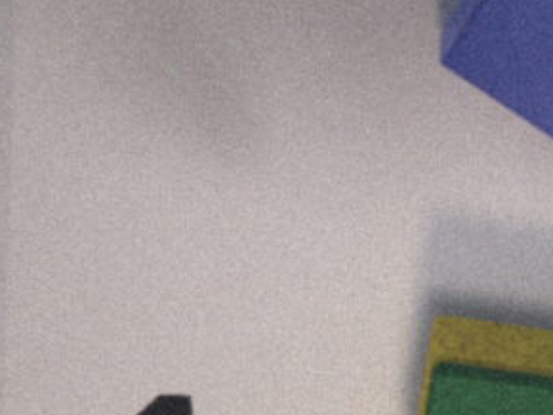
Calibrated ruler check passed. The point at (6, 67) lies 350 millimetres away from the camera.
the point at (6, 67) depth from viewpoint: 350 millimetres
